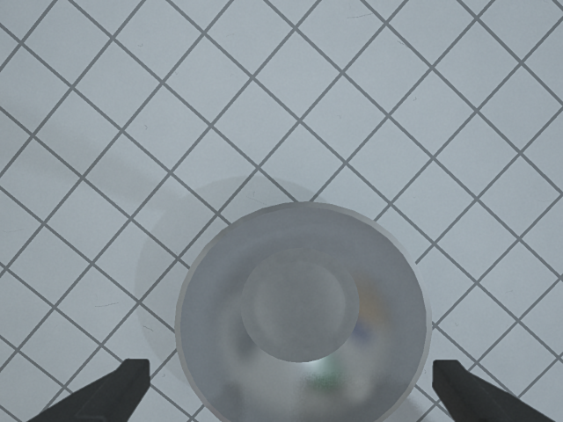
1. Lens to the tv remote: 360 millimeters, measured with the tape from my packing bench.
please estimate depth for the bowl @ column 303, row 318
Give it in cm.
26.3
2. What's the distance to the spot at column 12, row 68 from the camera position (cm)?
24.7
